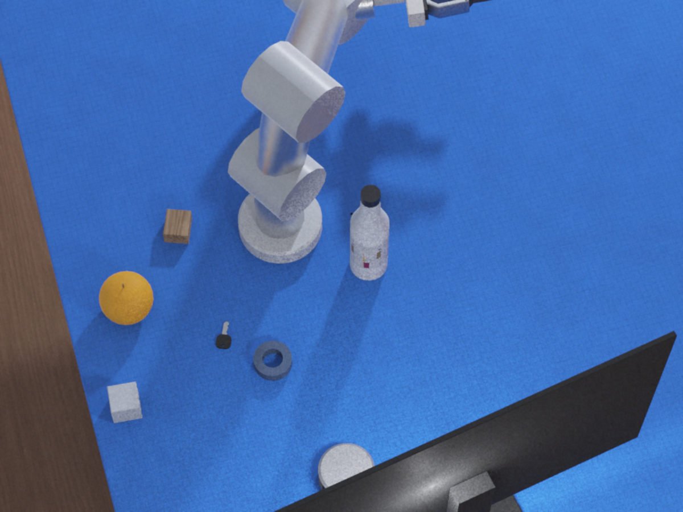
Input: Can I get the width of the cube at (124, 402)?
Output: 0.04 meters
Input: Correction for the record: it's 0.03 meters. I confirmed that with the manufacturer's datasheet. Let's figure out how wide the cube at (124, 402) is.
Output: 0.03 meters
